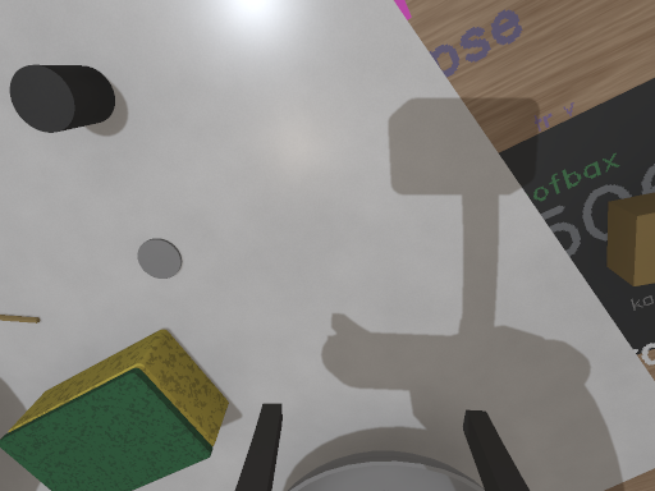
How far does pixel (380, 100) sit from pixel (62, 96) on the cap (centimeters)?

12.4 cm

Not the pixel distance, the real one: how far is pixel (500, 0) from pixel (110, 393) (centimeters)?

24.2 cm

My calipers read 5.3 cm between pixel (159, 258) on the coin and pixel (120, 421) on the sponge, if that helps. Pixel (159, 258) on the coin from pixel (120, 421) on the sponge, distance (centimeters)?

5.3 cm

